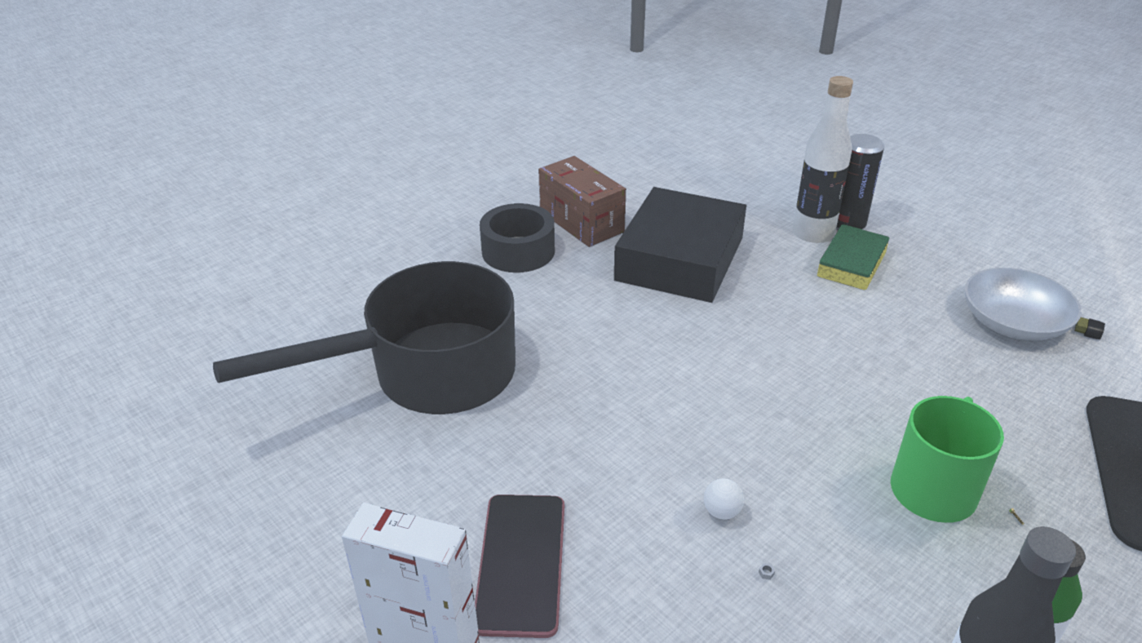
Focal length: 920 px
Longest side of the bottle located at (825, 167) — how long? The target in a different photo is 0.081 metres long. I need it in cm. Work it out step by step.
Distance ~ 124.3 cm
Edge pixels: (810, 242), (843, 76)
Span in pixels = sqrt((843 - 810)**2 + (242 - 76)**2) = 169 px
Actual span = distance * span in pixels / focal length = 124.3 * 169 / 920 = 22.8 cm
